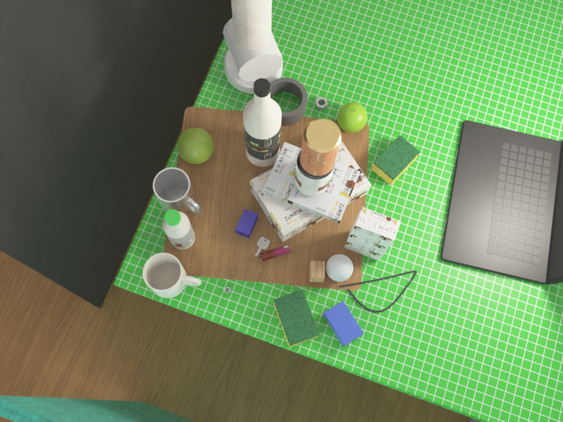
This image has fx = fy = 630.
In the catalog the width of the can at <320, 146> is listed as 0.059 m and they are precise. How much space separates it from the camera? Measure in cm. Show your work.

True size ≈ 5.9 cm (your figure)
Endpoints: (302, 142), (337, 151)
Apparent size = √((337 − 302)² + (151 − 142)²) = 36 px
Depth = focal length × true size ÷ apparent size = 630 × 5.9 ÷ 36 = 103.2 cm
